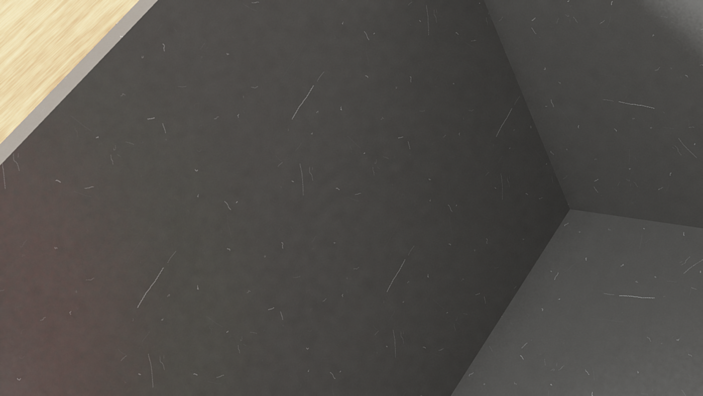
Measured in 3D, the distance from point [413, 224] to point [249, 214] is 8.8 cm.
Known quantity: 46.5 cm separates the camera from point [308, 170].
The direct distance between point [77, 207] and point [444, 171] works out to 17.5 cm.
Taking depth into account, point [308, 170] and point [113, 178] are 8.5 cm apart.
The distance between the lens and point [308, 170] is 46.5 cm.
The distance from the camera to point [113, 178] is 40 cm.
